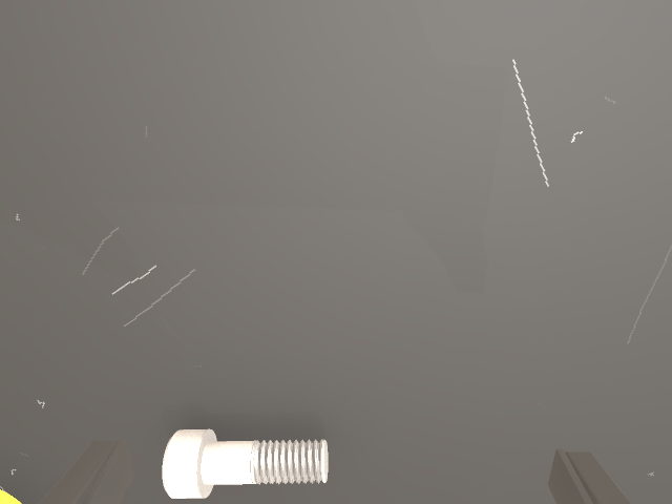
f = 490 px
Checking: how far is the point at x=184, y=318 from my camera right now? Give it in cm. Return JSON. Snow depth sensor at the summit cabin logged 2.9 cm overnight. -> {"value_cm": 18}
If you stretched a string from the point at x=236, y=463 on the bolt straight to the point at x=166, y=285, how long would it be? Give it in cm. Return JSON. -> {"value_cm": 7.2}
